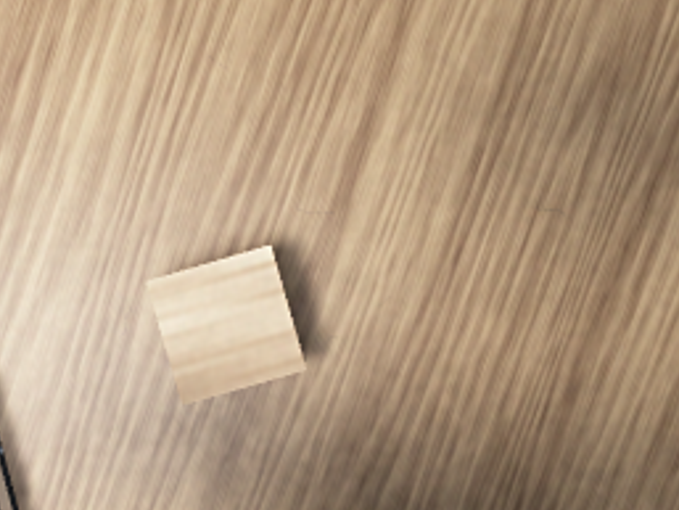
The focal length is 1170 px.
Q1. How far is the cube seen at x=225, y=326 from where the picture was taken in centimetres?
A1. 27.9

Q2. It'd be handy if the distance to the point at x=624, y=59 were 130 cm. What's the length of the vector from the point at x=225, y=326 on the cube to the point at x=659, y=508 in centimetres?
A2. 12.8

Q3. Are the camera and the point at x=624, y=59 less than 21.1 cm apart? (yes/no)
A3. no

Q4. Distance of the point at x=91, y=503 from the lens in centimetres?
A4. 30.5

